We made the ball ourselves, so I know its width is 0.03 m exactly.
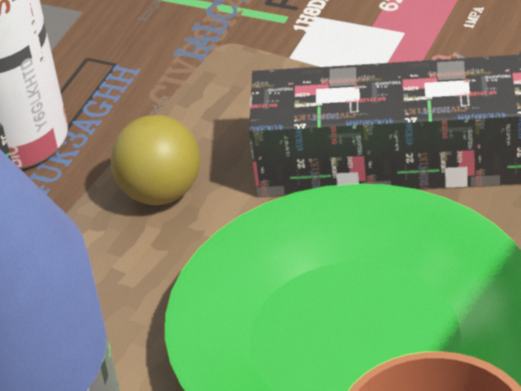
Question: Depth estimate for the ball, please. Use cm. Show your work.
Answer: True size = 3.0 cm (as stated)
Opposite edges: (124, 128), (186, 190)
Apparent size = √((186 − 124)² + (190 − 128)²) = 88 px
Focal length ≈ 1660 px
Distance = focal length × true size / apparent size = 1660 × 3.0 / 88 = 56.6 cm
